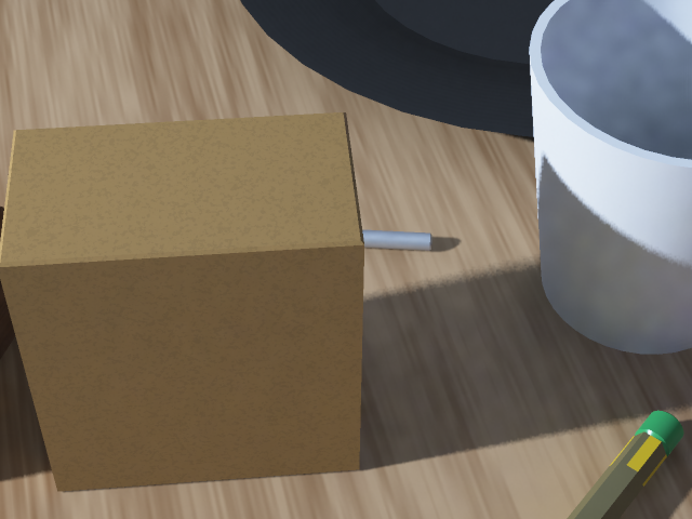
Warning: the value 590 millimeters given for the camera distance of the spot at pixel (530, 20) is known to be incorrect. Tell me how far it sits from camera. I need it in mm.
507 millimeters
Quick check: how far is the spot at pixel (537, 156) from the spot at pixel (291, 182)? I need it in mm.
89 millimeters
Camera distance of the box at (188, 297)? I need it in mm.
312 millimeters
